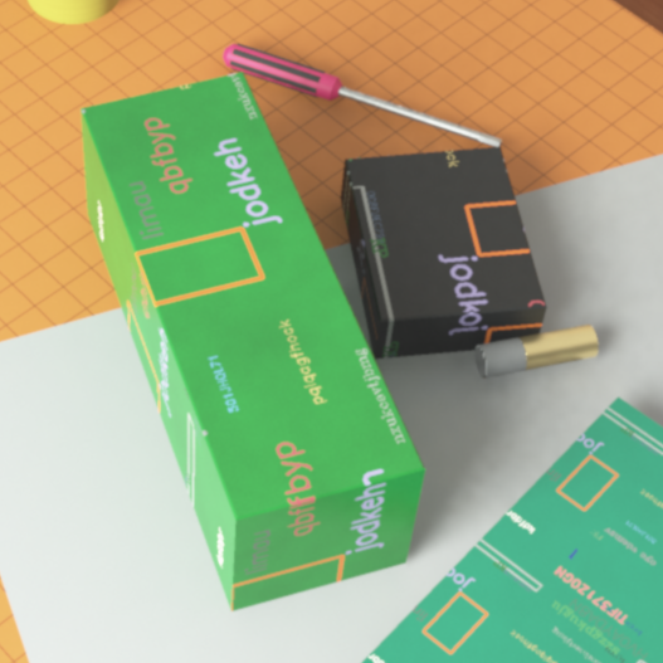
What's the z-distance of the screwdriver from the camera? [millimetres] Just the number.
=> 844
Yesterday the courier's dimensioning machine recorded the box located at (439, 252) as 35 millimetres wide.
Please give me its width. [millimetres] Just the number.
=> 35
